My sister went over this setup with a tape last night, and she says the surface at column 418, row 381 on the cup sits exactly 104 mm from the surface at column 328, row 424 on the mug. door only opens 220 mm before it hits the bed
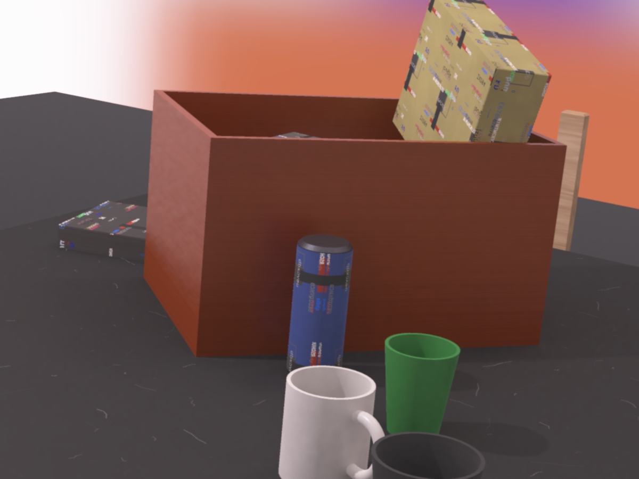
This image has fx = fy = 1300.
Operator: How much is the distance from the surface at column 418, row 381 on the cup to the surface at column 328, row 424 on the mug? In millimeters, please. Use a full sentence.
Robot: Between the surface at column 418, row 381 on the cup and the surface at column 328, row 424 on the mug, the distance is 104 mm.
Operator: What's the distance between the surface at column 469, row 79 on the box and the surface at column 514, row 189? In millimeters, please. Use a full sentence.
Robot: The direct distance between the surface at column 469, row 79 on the box and the surface at column 514, row 189 works out to 96 mm.
